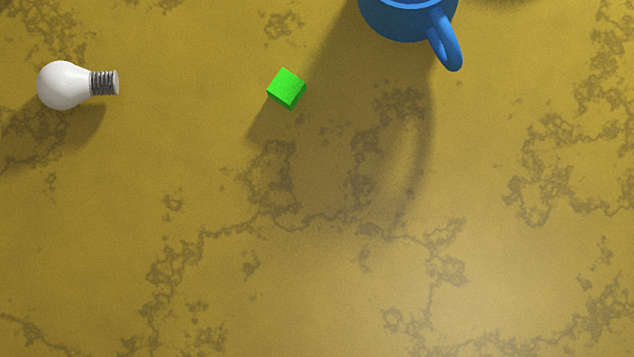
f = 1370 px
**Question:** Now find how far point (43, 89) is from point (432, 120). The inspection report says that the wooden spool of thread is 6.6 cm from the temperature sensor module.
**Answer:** 25.5 cm

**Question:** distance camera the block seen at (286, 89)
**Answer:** 89.8 cm

